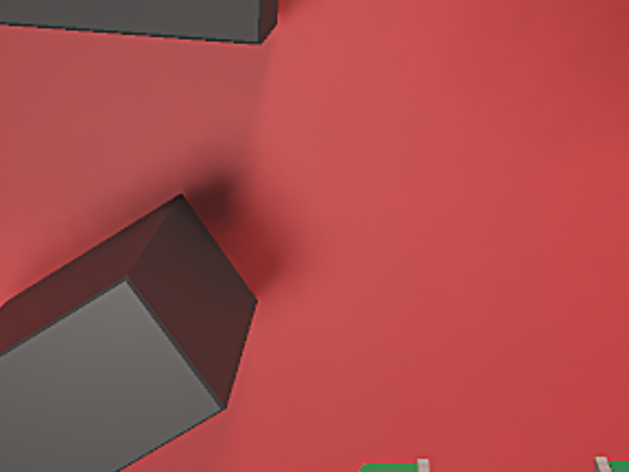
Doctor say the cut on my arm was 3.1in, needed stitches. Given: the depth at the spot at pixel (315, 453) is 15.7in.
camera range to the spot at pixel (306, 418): 15.5in
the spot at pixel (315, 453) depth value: 15.7in
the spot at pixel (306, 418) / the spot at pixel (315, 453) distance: 0.6in
